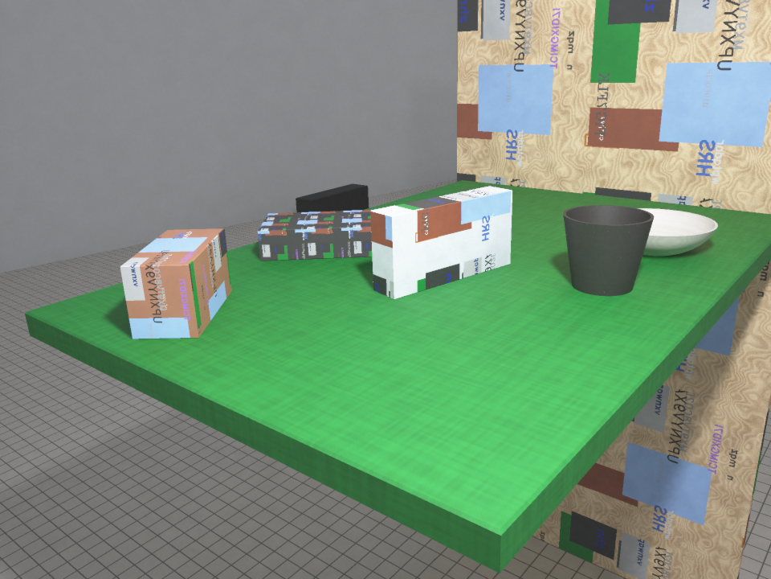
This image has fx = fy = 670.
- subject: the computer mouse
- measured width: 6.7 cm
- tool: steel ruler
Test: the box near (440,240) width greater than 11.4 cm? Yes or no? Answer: No.
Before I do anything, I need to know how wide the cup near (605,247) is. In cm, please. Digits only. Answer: 7.4
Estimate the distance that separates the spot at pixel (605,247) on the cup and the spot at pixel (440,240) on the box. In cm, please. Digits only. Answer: 17.1
